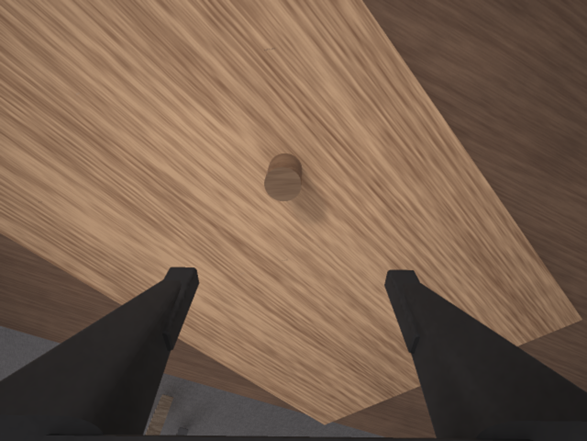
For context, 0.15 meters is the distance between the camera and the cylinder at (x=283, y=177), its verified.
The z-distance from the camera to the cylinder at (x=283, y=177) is 0.15 meters.
